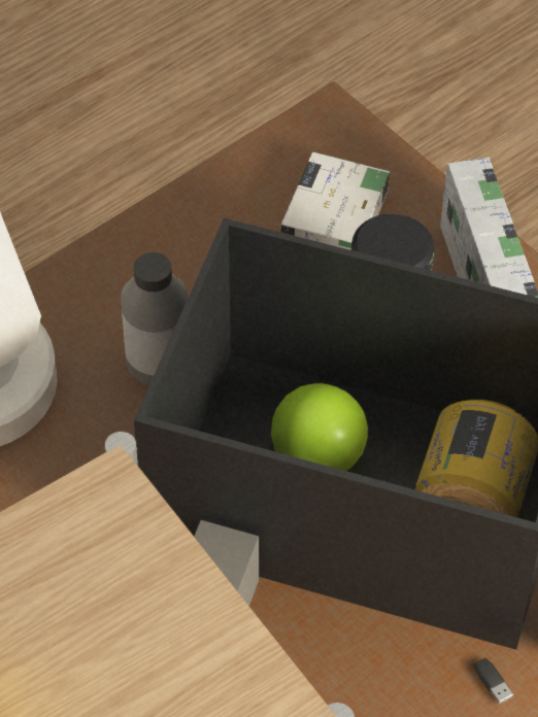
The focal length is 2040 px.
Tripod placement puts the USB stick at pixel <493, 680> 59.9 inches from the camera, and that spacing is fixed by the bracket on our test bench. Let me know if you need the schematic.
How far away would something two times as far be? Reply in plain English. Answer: That comes to 119.8 inches.
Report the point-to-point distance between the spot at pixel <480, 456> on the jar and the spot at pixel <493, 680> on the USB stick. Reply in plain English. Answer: I get 6.6 inches.
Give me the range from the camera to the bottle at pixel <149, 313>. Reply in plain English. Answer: 63.7 inches from the camera.
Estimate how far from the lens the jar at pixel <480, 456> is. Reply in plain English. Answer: Depth: 60.9 inches.
